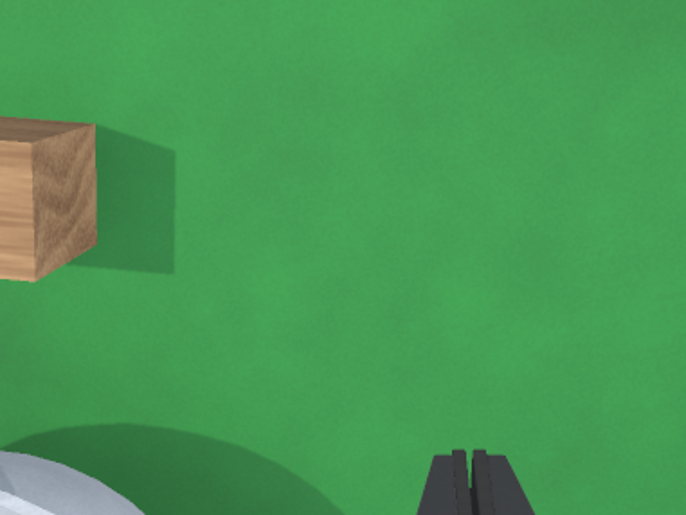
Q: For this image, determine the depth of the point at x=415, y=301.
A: Close to 19.1 centimetres.
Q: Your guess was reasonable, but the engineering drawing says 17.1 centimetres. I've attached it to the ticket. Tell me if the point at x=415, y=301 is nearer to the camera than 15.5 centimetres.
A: No
